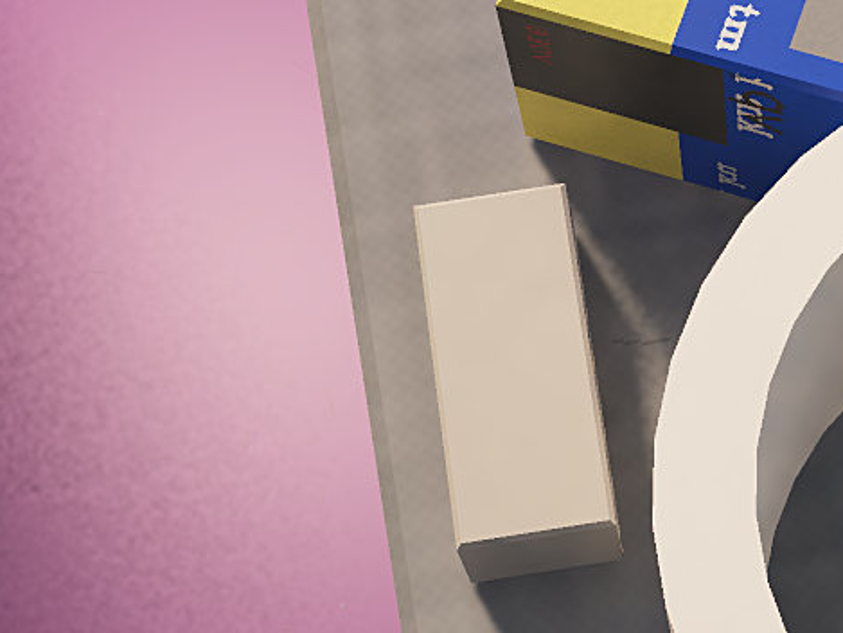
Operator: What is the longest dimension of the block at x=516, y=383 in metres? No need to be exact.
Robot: 0.04 metres
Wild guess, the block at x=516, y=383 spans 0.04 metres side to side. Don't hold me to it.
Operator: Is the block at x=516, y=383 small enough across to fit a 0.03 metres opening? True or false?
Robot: true
